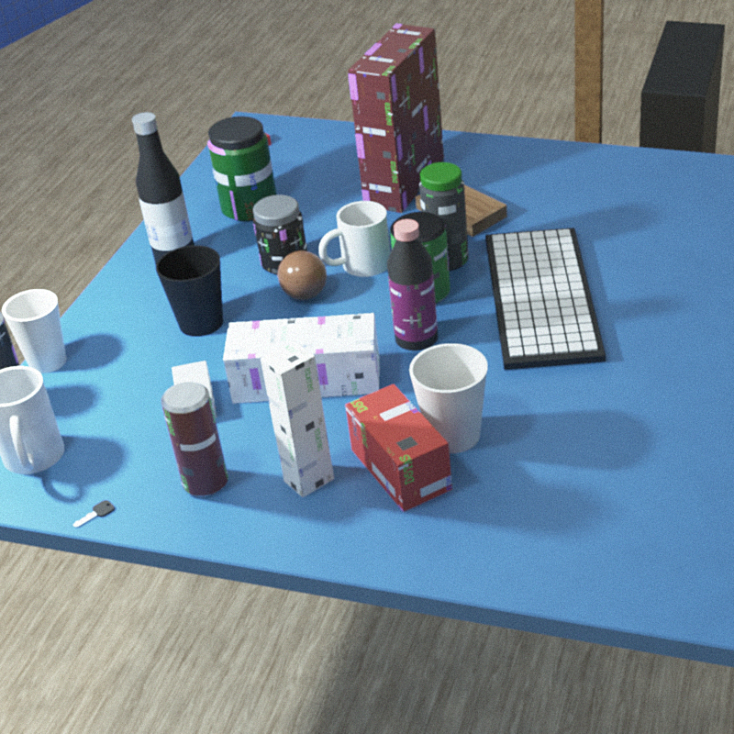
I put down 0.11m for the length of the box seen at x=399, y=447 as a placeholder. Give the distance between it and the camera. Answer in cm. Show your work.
True span ≈ 14.5 cm
Edge pixels: (360, 398), (439, 494)
Span in the image = √((439 − 360)² + (494 − 398)²) = 124 px
Focal length ≈ 1310 px
Depth = focal length × true span / span in the image = 1310 × 14.5 / 124 = 153.2 cm
